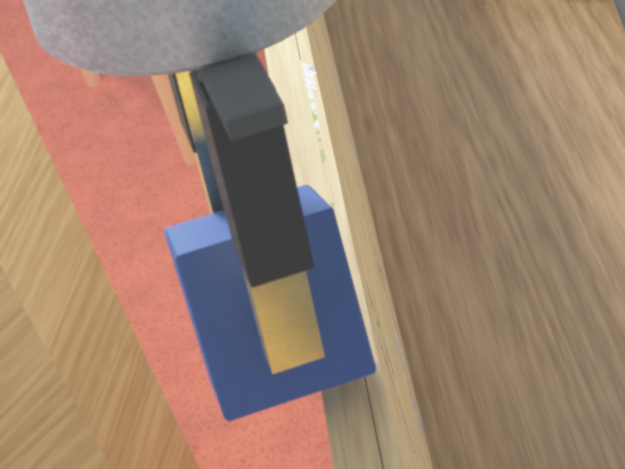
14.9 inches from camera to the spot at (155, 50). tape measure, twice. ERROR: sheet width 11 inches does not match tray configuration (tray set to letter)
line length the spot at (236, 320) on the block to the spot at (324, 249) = 1.6 inches
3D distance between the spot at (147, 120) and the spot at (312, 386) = 96.2 inches
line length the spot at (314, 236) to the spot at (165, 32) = 4.9 inches
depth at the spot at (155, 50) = 14.9 inches
